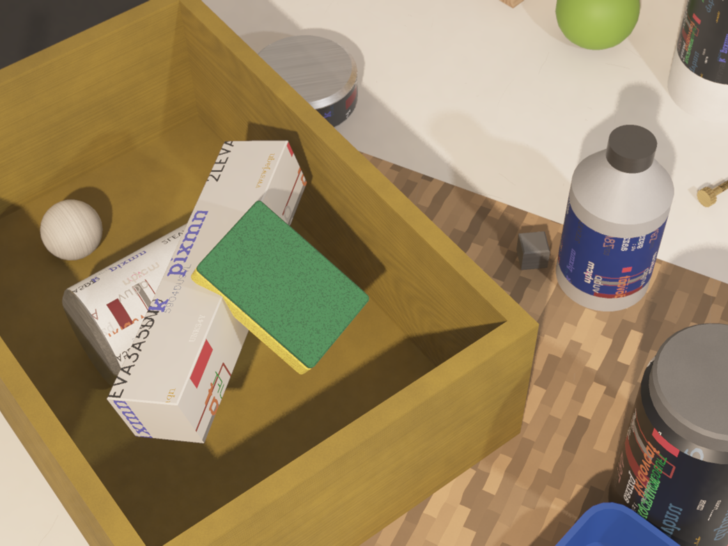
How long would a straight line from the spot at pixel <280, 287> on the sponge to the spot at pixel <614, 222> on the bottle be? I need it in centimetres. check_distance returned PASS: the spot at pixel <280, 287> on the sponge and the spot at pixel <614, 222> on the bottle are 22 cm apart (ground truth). 22
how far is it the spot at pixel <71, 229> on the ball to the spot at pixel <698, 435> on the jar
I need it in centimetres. 44.6
